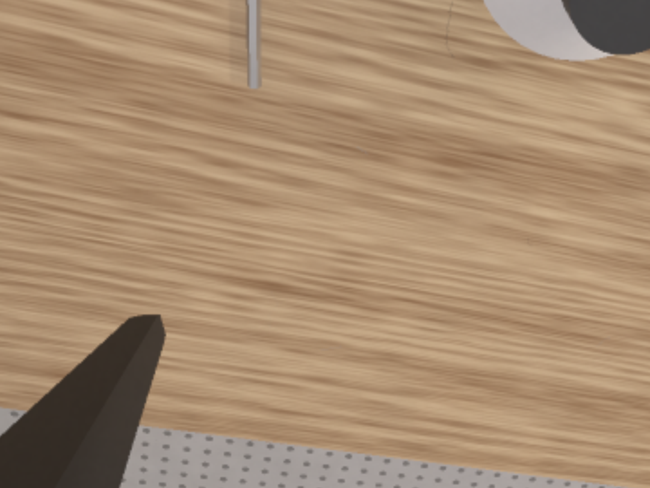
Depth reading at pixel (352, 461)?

It's roughly 167 centimetres from the lens.

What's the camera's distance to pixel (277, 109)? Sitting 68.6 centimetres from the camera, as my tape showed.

From what you told me, 68.6 centimetres.

